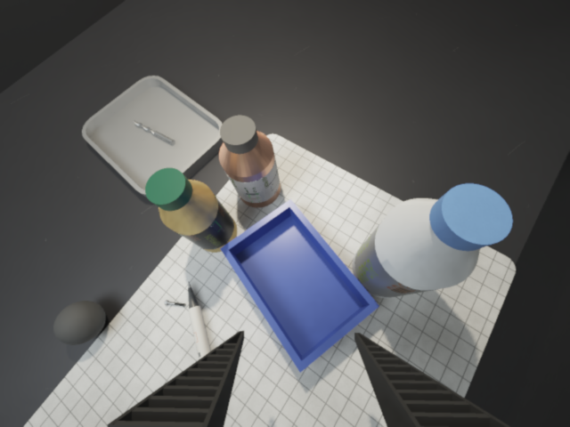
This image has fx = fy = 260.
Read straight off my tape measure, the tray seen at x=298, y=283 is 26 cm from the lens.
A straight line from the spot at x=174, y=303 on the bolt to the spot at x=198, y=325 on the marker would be 4 cm long.
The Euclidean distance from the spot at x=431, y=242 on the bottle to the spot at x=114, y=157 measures 37 cm.
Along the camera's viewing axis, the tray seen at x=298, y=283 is 26 cm out.
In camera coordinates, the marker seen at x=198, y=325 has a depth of 25 cm.
